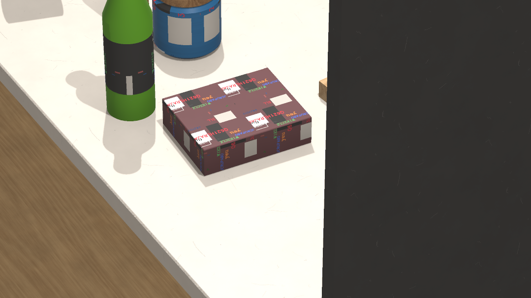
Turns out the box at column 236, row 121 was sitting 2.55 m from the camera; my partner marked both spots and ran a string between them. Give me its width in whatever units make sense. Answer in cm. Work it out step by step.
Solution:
Depth = 255.0 cm (as stated)
Edges: (176, 139), (297, 101)
Apparent size = sqrt((297 - 176)**2 + (139 - 101)**2) = 127 px
Focal length ~ 2120 px
True size = depth * apparent size / focal length = 255.0 * 127 / 2120 = 15.3 cm
